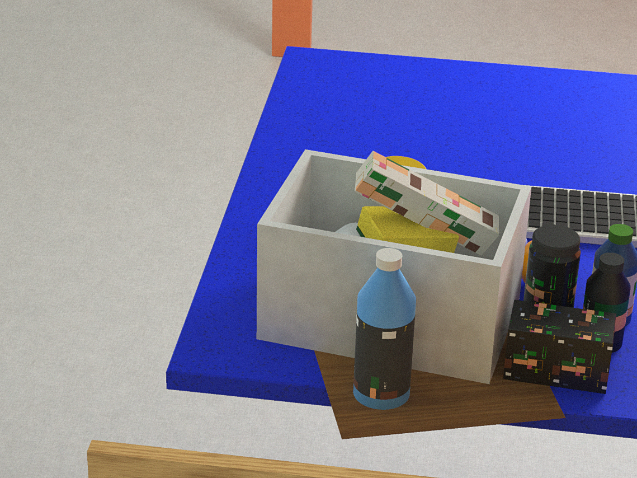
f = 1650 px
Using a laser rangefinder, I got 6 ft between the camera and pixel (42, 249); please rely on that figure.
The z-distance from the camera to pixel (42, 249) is 6 ft.
